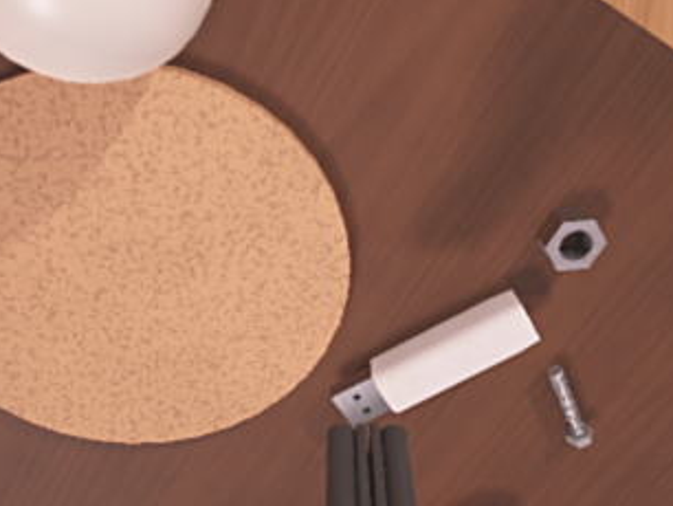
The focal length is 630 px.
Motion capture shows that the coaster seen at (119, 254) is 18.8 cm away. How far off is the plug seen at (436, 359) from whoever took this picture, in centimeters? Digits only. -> 20.8
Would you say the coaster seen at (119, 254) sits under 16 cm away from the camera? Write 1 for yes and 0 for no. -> 0
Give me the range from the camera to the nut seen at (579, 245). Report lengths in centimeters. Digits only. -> 20.3
